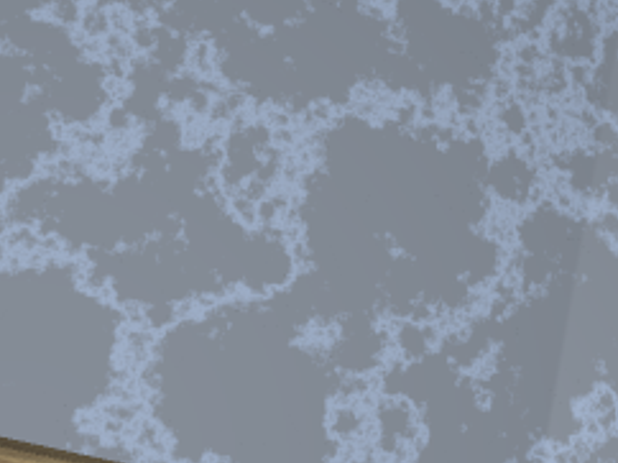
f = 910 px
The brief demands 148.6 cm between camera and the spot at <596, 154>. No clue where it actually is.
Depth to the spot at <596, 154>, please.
105.9 cm

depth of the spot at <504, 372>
100.1 cm

